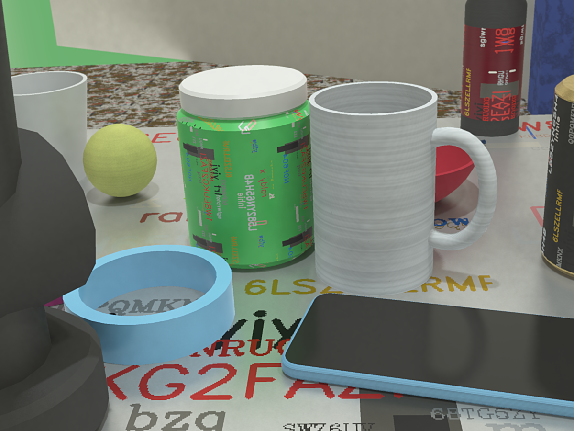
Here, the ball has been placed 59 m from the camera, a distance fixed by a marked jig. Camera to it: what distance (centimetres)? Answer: 59 m can't be right. It looks like about 59 centimeters.
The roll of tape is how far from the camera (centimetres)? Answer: approximately 40 centimeters
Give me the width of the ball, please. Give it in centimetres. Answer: approximately 5.5 centimeters
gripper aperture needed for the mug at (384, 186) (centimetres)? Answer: approximately 10.3 centimeters
